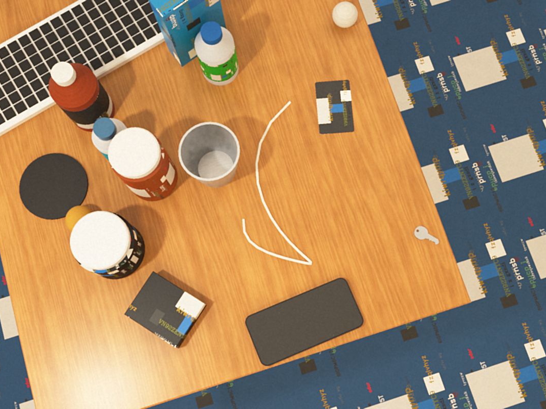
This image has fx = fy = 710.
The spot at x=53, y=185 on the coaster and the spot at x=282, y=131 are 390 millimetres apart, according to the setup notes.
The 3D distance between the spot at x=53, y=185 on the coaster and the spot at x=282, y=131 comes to 390 millimetres.
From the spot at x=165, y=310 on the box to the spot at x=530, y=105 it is 1564 millimetres.
